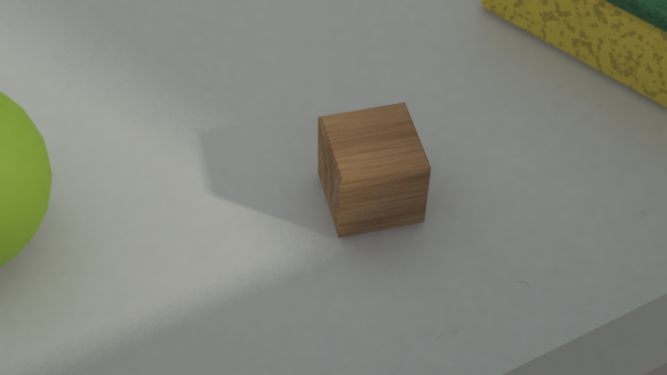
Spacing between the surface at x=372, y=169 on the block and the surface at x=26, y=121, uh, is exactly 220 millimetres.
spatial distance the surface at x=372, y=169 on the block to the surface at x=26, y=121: 220 millimetres.
